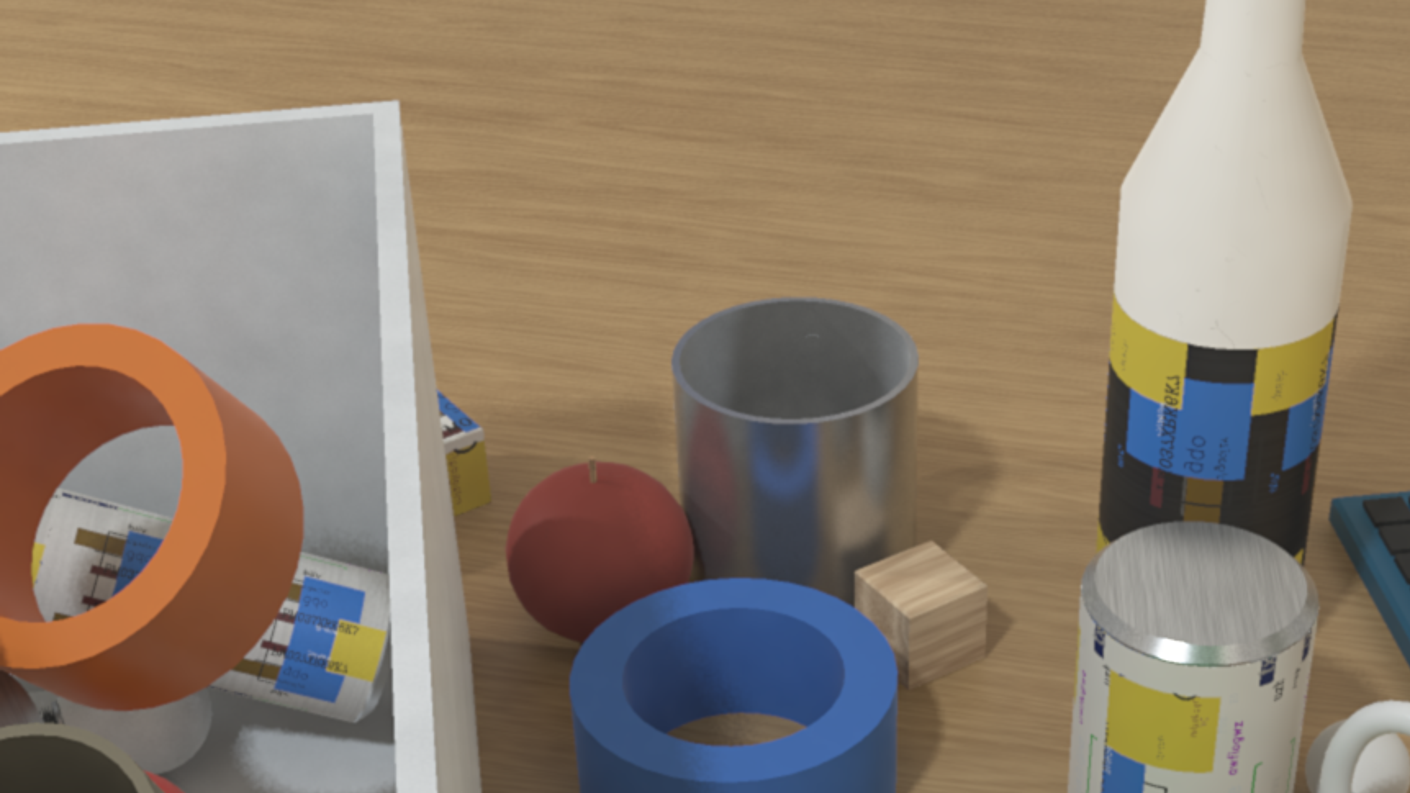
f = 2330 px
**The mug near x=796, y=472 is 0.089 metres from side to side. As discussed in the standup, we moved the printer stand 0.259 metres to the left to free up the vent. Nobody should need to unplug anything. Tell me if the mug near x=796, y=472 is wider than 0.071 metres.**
yes

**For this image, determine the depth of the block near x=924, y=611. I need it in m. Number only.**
0.845

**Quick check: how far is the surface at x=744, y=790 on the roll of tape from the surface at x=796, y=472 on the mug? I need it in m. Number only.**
0.141

